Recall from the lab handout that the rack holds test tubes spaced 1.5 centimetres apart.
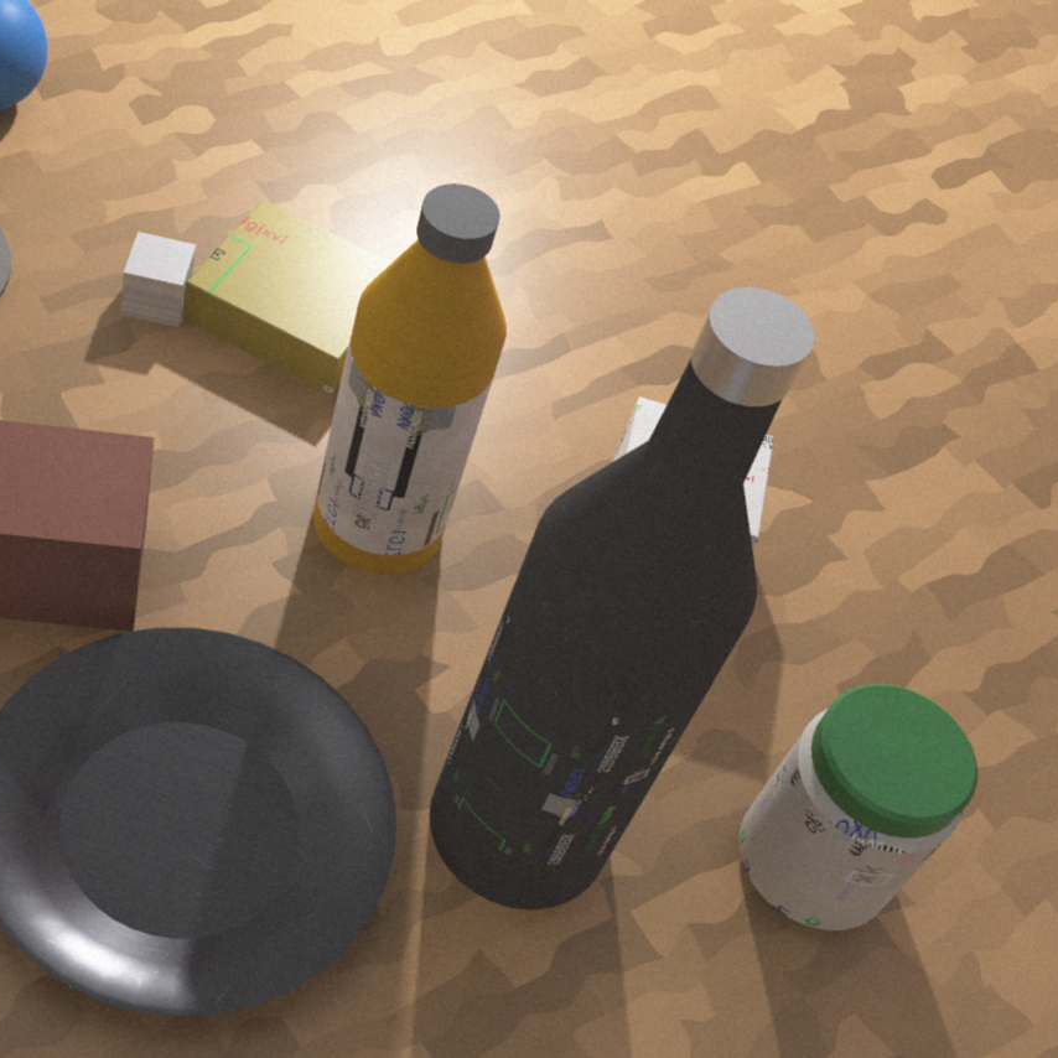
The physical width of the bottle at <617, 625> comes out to 7.3 centimetres.
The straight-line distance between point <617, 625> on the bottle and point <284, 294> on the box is 35.4 centimetres.
